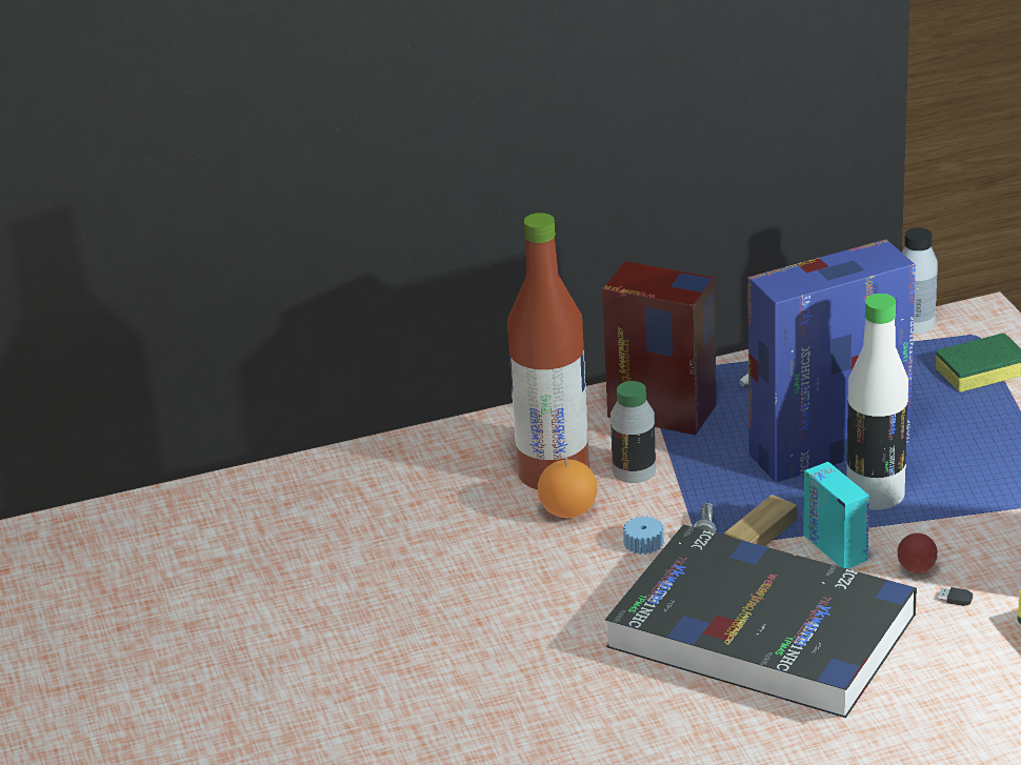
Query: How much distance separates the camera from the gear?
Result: About 8.7 feet.
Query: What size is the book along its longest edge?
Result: About 0.8 feet.
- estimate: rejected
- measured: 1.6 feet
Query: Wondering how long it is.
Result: 1.6 feet.
